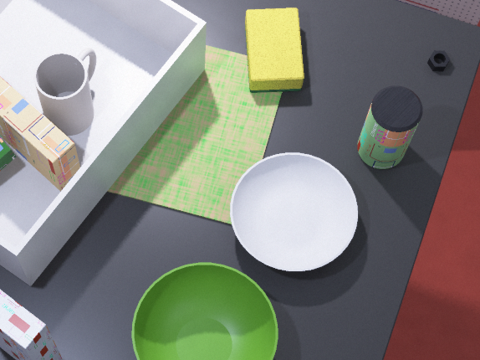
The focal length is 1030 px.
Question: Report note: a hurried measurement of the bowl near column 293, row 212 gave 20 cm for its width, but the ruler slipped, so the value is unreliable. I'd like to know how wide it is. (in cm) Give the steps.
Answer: Depth ≈ 137.0 cm
Opposite edges: (230, 211), (357, 211)
Apparent size = 357 − 230 = 127 px
Actual size = depth × apparent size / focal length = 137.0 × 127 / 1030 = 16.9 cm
